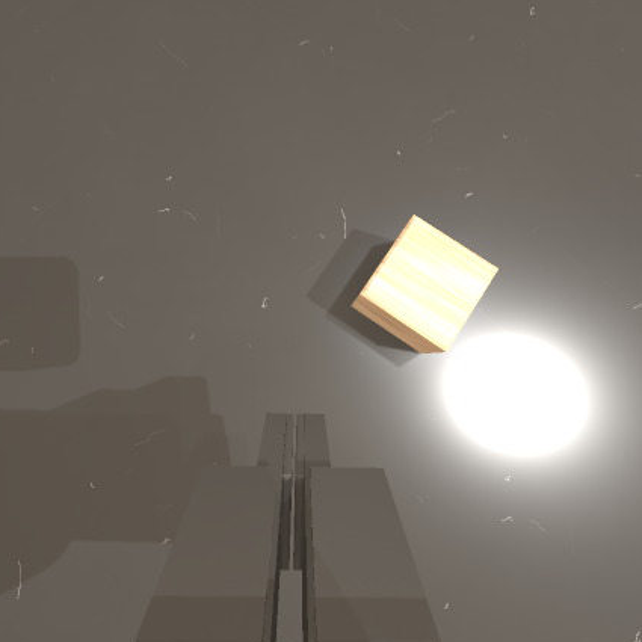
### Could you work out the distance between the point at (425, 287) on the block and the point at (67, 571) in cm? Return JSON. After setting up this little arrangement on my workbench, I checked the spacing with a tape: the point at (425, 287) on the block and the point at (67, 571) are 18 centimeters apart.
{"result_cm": 18}

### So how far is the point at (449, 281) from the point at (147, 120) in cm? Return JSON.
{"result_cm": 15.8}

